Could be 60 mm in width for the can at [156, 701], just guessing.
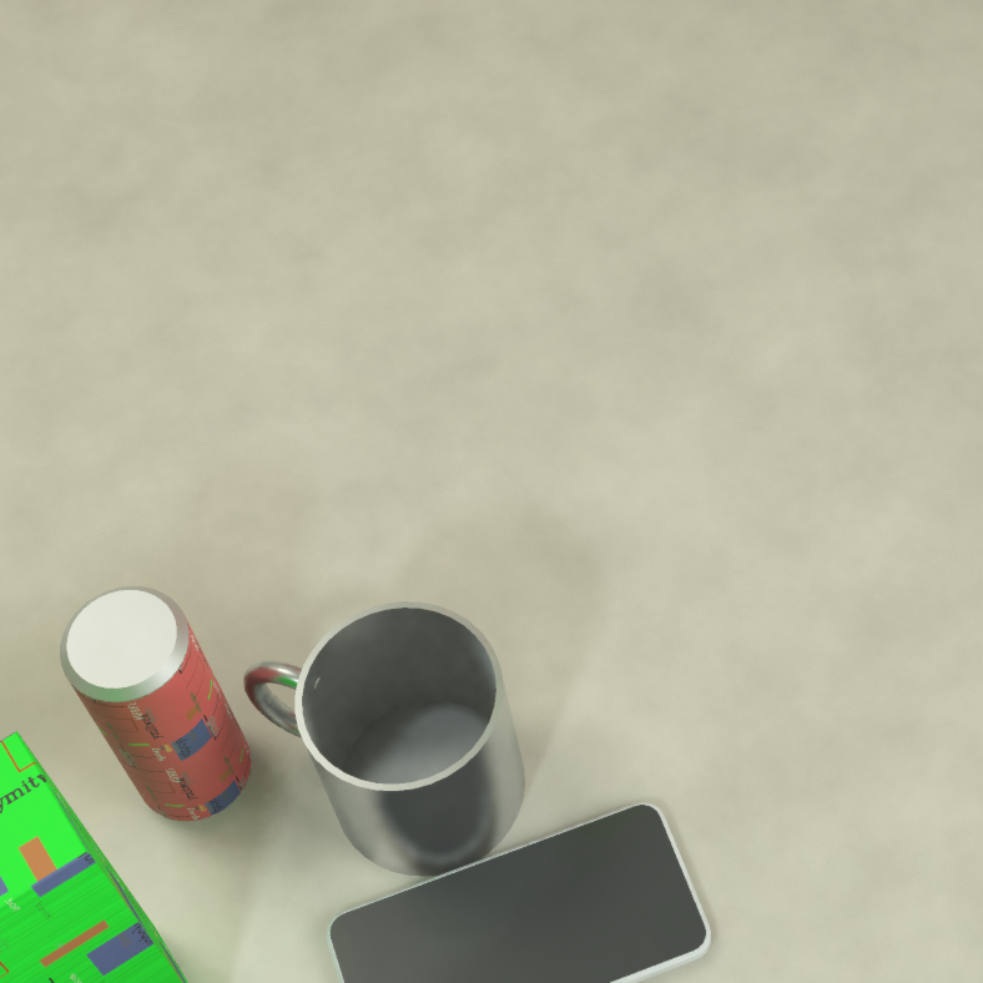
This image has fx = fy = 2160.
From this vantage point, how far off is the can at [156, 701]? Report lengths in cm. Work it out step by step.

Real span ≈ 5.1 cm
Endpoints: (101, 732), (213, 676)
Span in the image = √((213 − 101)² + (732 − 676)²) = 125 px
Depth = focal length × real span / span in the image = 2160 × 5.1 / 125 = 88.1 cm
